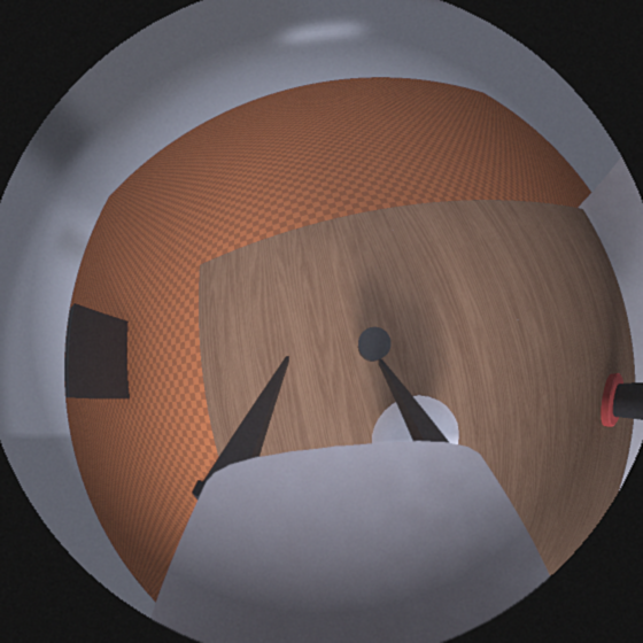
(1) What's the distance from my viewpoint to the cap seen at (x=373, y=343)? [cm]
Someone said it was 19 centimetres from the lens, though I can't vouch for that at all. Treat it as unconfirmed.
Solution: 15.9
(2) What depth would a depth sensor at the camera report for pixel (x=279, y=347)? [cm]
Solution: 20
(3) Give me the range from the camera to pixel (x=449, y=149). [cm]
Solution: 118.7
